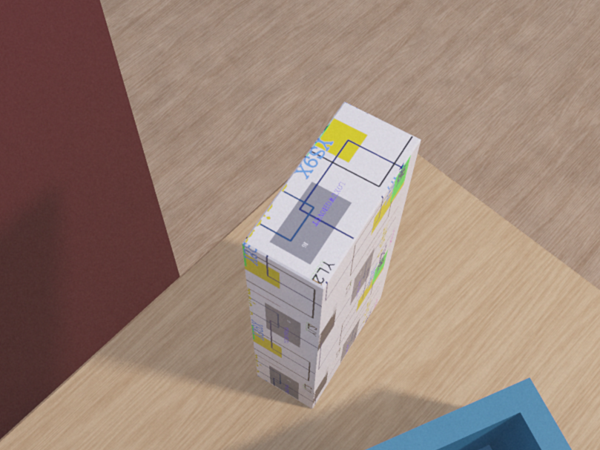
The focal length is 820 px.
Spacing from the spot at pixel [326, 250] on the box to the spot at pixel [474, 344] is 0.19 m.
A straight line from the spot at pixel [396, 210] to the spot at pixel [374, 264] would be 0.03 m long.
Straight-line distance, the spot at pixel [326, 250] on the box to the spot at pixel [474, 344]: 0.19 m.
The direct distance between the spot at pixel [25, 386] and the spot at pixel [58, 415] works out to 0.76 m.
